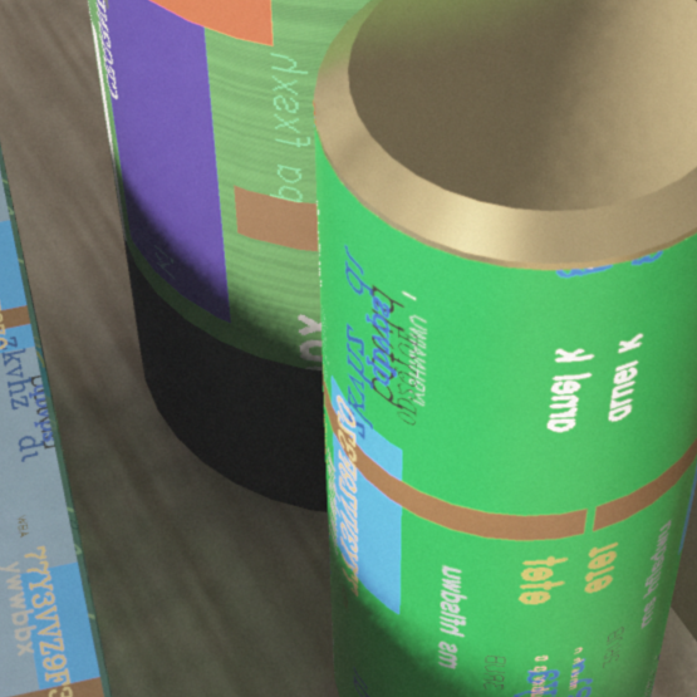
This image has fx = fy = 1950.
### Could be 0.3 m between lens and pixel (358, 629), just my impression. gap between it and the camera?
It's roughly 0.29 m from the lens.

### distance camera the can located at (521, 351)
It's roughly 0.222 m from the lens.

